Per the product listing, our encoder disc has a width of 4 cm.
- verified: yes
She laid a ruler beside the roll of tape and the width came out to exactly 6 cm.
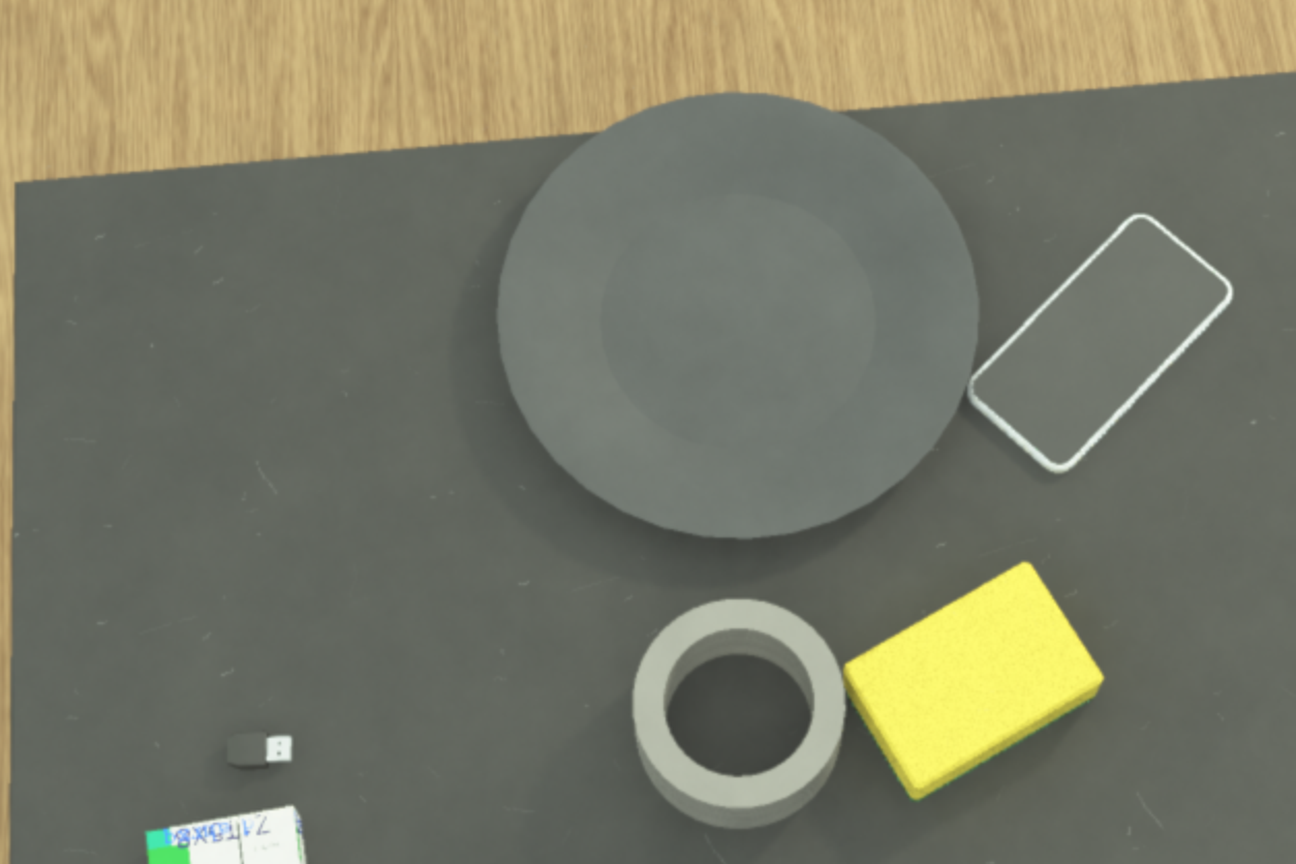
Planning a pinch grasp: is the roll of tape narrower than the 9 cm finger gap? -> Yes
